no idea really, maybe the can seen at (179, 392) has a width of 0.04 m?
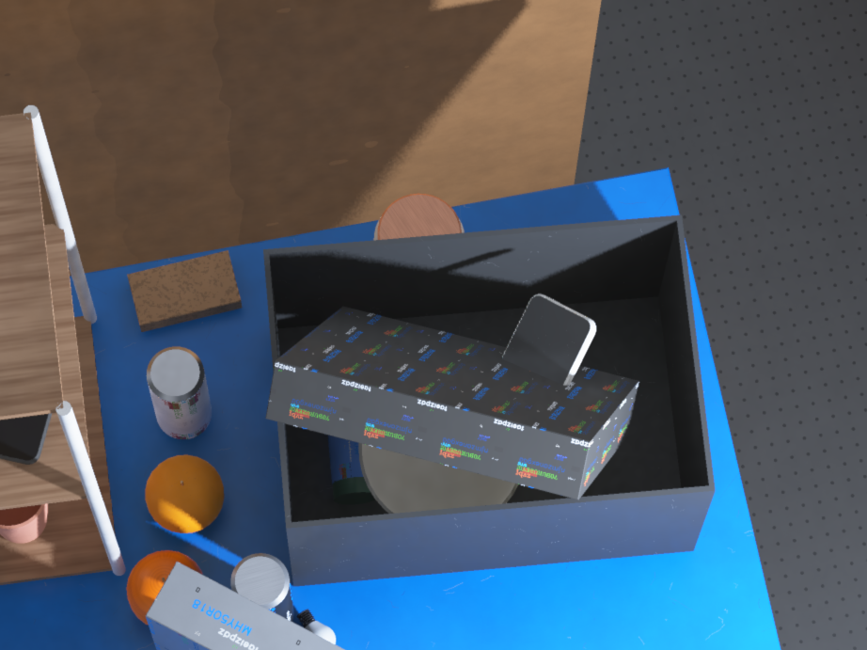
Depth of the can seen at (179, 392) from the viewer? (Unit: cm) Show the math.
Real span ≈ 5.1 cm
Opposite edges: (151, 398), (207, 387)
Span in the image = sqrt((207 - 151)^2 + (398 - 387)^2) = 57 px
Focal length ≈ 3240 px
Distance from the camera = focal length * real span / span in the image = 3240 * 5.1 / 57 = 289.9 cm
